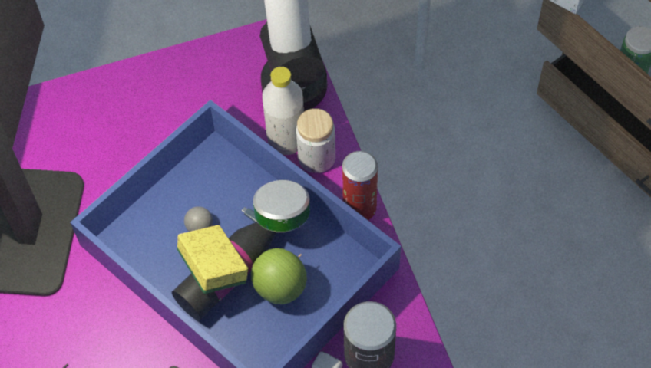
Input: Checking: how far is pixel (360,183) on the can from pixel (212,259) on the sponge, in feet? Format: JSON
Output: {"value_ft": 0.8}
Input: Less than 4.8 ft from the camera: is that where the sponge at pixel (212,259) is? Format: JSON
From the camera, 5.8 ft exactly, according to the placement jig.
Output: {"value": false}
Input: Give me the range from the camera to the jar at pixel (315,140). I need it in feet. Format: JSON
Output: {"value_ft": 6.1}
